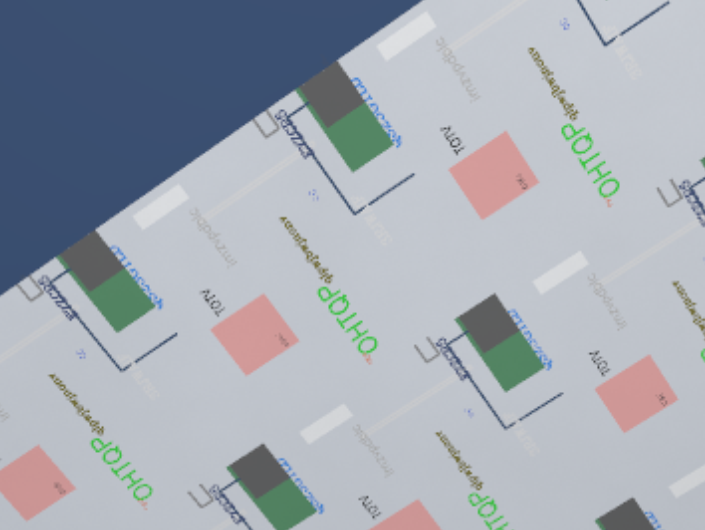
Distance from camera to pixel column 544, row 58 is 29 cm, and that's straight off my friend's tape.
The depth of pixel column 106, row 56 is 28 cm.
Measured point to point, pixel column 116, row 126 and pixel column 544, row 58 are 11.3 cm apart.
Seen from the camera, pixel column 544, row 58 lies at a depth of 29 cm.
